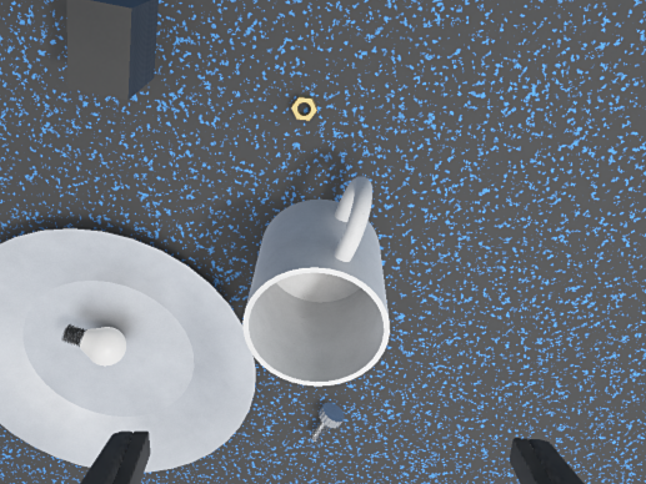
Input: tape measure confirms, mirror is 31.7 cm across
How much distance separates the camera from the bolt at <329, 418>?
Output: 44.5 cm
